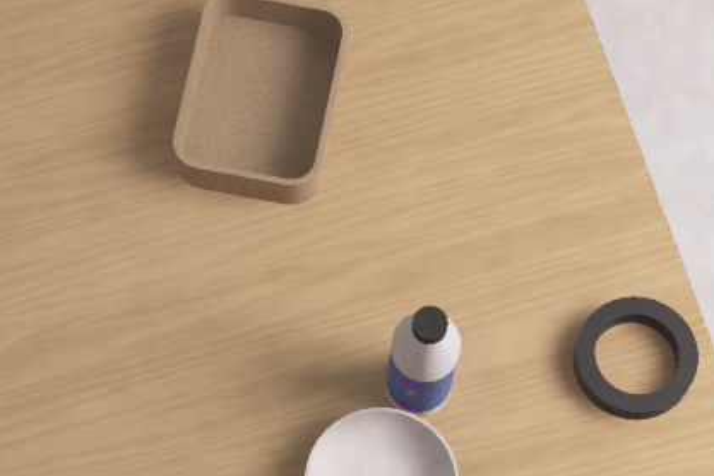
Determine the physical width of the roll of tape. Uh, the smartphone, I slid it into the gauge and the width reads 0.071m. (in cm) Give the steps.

Distance: about 198.4 cm
Opposite edges: (574, 357), (697, 357)
Size in pixels = 697 - 574 = 123 px
Focal length: about 2210 px
Actual size = distance * size in pixels / focal length = 198.4 * 123 / 2210 = 11.0 cm
